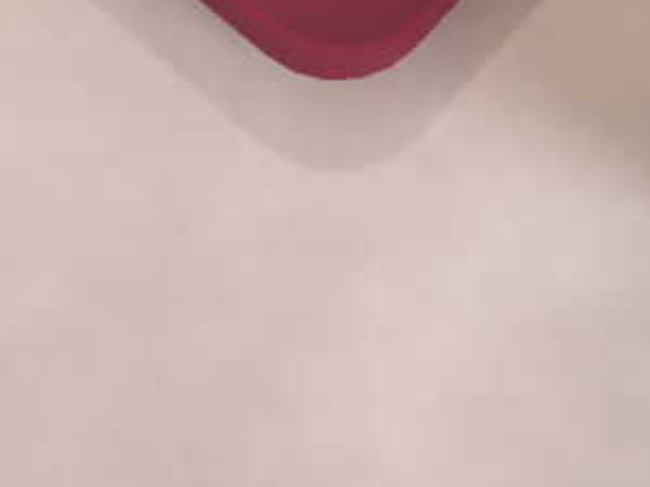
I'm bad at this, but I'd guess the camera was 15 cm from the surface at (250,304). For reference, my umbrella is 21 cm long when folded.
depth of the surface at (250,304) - 25 cm
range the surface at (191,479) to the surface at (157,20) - 11.4 cm
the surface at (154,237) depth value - 25.2 cm
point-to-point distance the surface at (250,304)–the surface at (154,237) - 2.8 cm
